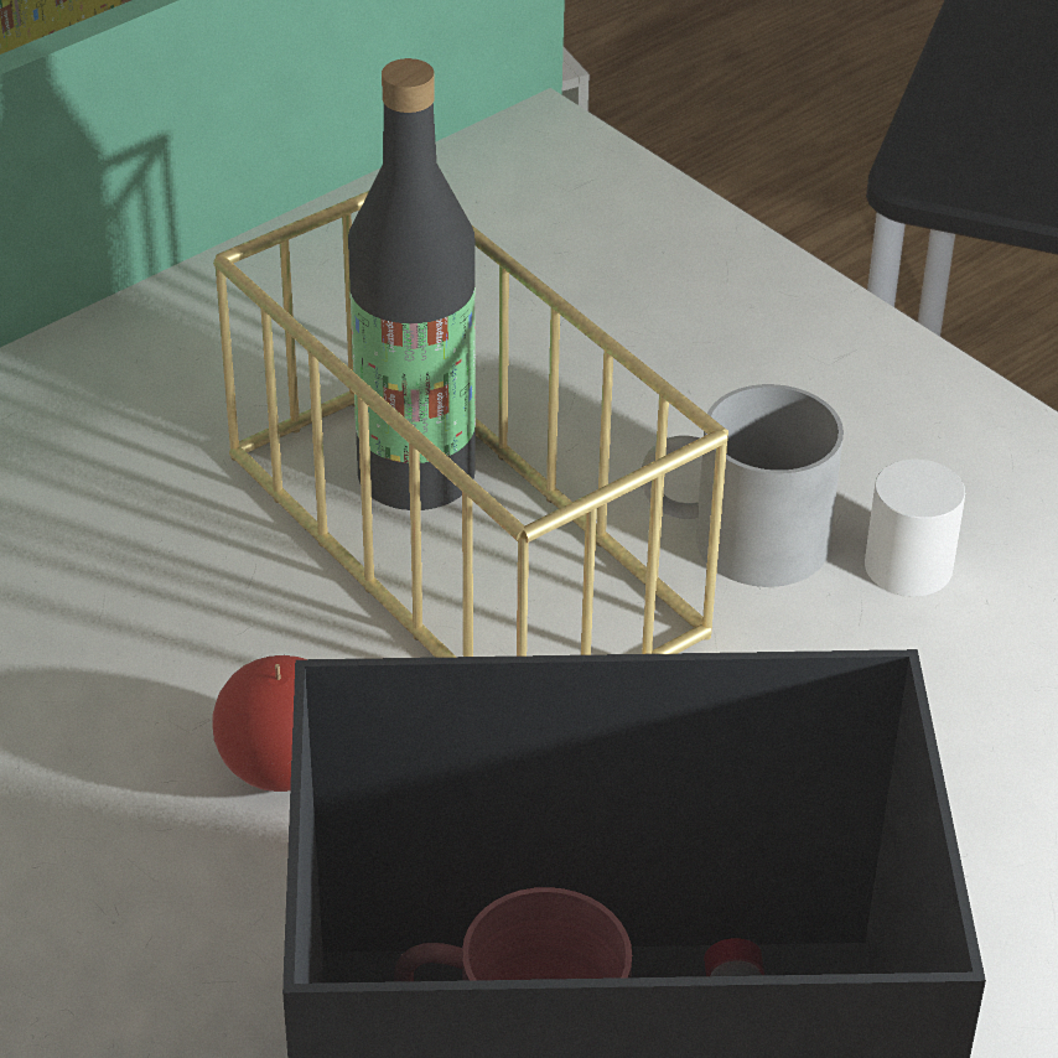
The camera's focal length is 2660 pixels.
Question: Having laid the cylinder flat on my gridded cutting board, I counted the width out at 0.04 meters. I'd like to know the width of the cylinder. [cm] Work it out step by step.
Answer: Actual size ≈ 4.0 cm, as given
So the width is 4.0 cm.
